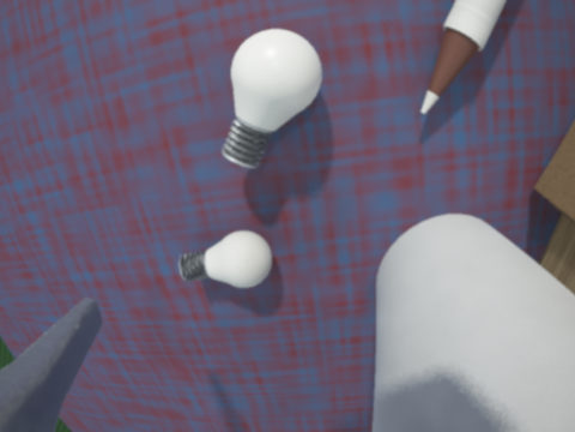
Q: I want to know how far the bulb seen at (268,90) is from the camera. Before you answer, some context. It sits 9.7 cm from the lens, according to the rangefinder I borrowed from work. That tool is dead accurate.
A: 9.7 cm
